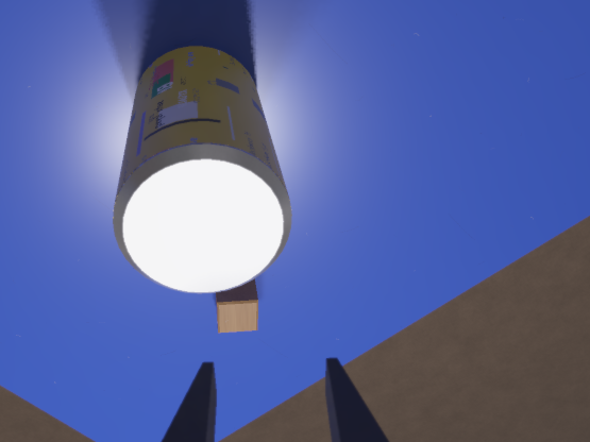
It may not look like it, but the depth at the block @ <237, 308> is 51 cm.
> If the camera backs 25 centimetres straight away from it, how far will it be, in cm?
76
